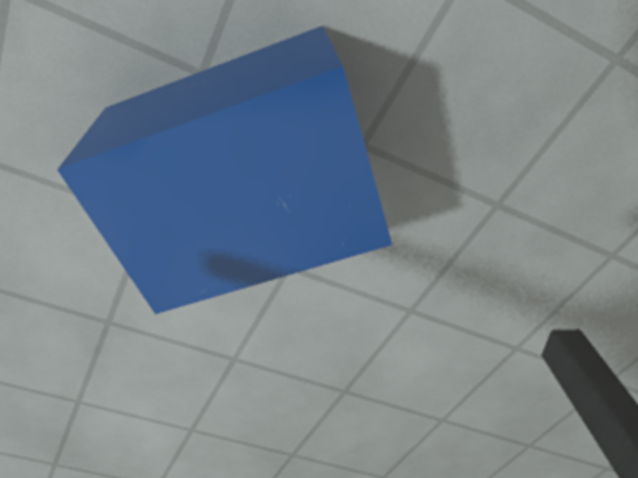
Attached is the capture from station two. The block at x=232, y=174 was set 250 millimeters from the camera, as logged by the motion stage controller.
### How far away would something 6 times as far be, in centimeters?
150 cm

